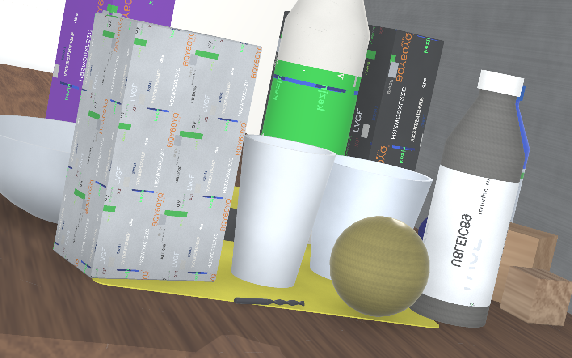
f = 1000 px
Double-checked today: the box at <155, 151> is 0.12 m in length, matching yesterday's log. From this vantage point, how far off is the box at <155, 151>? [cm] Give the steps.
Real size ~ 12.0 cm (from the question)
Opposite edges: (128, 278), (179, 28)
Apparent size = sqrt((179 - 128)**2 + (278 - 28)**2) = 255 px
Depth = focal length * real size / apparent size = 1000 * 12.0 / 255 = 47.1 cm
